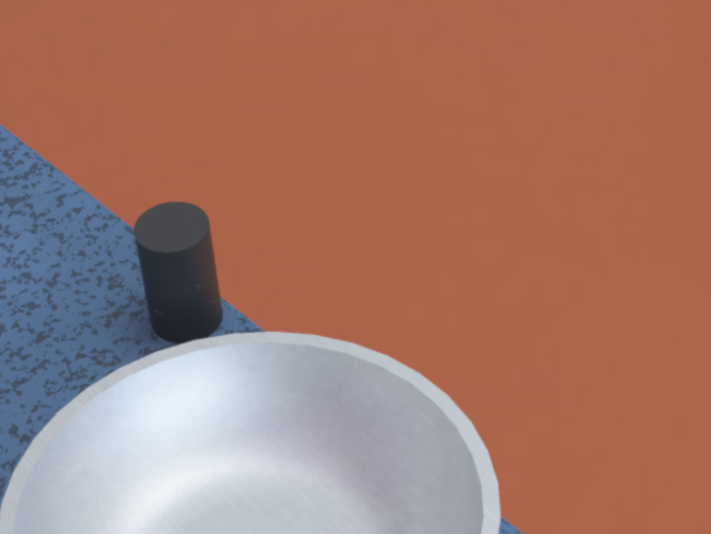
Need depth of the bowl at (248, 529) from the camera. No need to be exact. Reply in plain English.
37 cm.
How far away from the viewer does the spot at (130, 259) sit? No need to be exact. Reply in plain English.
It's about 43 cm away.
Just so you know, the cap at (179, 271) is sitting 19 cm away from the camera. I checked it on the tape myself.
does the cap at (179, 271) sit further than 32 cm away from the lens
no
